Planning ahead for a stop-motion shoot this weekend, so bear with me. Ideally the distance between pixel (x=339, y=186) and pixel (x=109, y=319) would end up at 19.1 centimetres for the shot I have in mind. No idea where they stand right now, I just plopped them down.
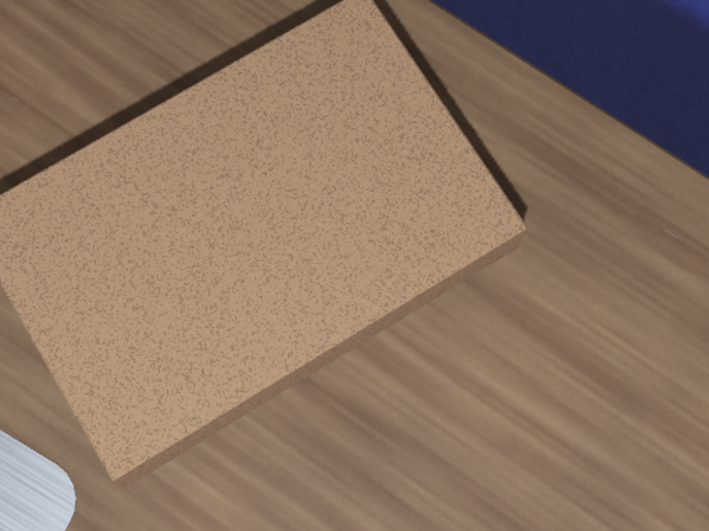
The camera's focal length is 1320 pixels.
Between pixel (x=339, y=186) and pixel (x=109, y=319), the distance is 9.6 centimetres.
